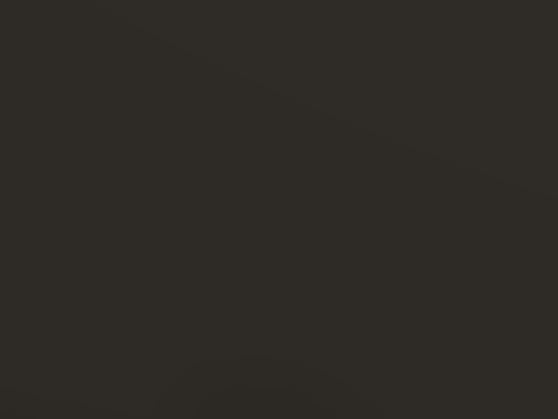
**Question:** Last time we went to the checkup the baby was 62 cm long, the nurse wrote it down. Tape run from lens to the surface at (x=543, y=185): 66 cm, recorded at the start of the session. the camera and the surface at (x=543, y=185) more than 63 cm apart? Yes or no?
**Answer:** yes

